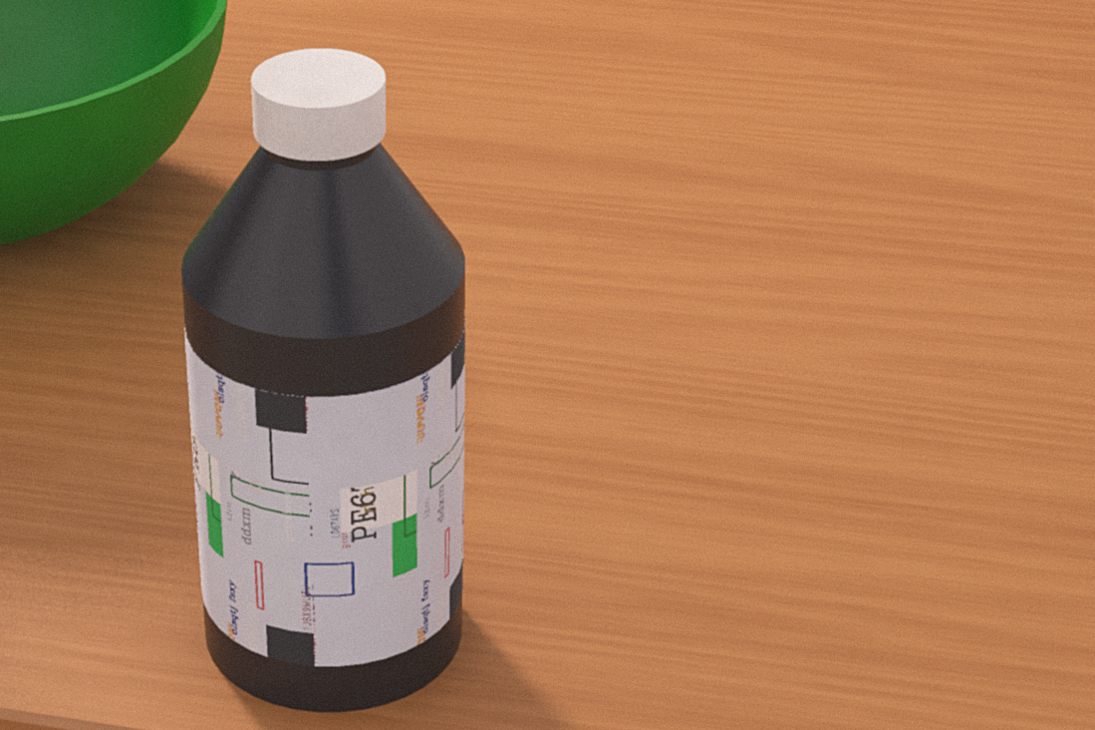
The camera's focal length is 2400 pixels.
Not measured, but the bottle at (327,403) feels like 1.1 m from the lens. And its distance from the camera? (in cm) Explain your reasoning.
Real span: about 6.5 cm
Endpoints: (188, 380), (463, 380)
Apparent span = 463 - 188 = 275 px
Depth = focal length * real span / apparent span = 2400 * 6.5 / 275 = 56.7 cm
